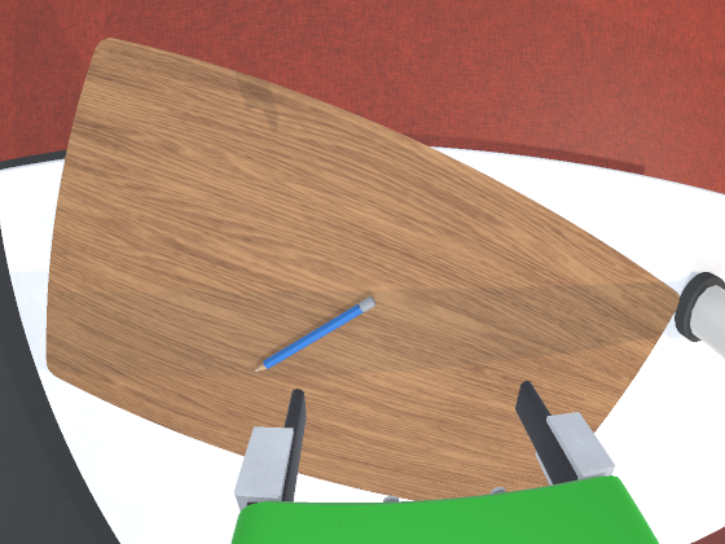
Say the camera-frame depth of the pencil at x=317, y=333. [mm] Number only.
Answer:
373
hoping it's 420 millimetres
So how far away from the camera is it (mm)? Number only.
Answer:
373
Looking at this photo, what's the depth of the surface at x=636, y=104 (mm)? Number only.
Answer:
907
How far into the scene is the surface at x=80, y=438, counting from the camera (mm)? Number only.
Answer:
425
